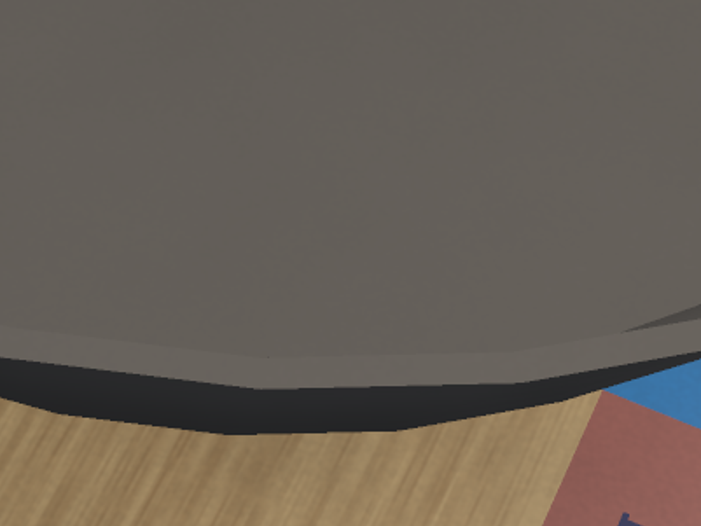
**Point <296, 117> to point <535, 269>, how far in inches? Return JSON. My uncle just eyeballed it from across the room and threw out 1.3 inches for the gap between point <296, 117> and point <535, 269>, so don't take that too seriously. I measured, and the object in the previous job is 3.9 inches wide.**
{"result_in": 1.2}

